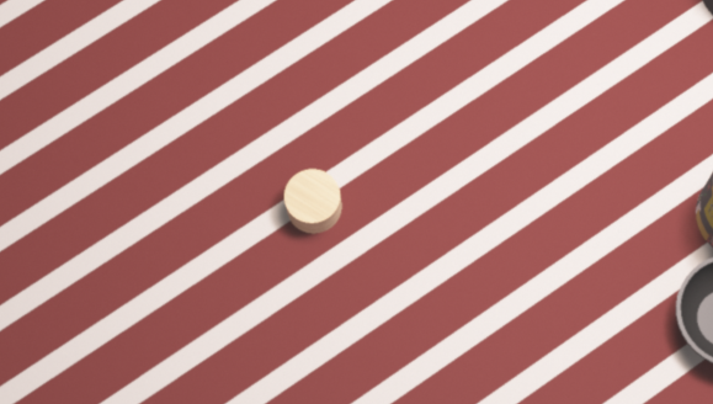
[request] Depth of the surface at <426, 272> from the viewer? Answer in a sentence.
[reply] The distance from the camera to the surface at <426, 272> is 1.24 meters.
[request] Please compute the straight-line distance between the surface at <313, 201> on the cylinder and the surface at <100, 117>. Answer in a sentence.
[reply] Measured in 3D, the distance from the surface at <313, 201> on the cylinder to the surface at <100, 117> is 0.19 meters.
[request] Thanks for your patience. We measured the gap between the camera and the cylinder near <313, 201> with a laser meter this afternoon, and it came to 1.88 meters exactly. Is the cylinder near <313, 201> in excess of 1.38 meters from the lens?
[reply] Yes
